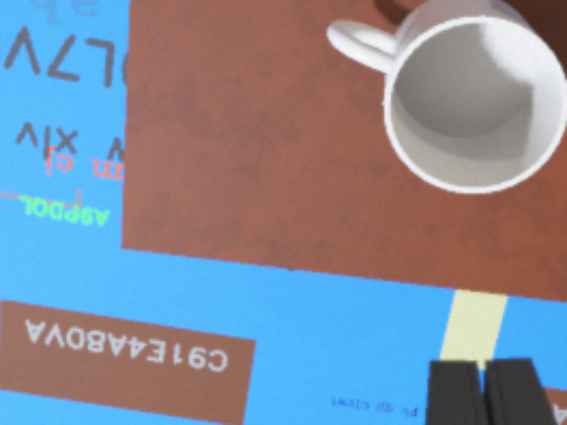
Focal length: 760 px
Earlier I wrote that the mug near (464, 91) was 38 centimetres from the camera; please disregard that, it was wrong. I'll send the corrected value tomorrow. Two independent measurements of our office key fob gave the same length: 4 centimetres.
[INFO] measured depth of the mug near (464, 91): 44 centimetres.
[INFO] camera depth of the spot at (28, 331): 56 centimetres.
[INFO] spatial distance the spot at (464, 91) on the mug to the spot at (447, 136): 3 centimetres.
